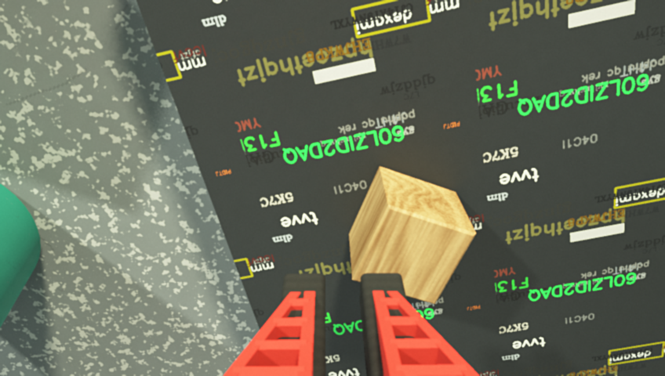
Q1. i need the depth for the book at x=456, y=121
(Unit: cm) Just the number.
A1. 16

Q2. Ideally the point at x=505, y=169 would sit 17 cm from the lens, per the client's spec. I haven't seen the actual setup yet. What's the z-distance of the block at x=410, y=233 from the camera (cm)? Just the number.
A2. 14

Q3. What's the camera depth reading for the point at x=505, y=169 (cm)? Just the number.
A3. 16

